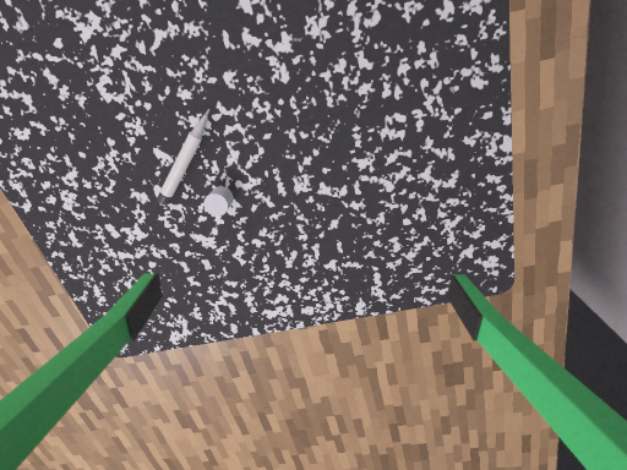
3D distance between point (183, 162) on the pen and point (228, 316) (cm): 16.5
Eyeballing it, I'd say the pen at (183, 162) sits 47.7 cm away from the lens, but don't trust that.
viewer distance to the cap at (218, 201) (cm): 29.9
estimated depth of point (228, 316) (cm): 37.5
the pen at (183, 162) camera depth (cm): 29.5
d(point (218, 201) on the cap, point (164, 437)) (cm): 35.2
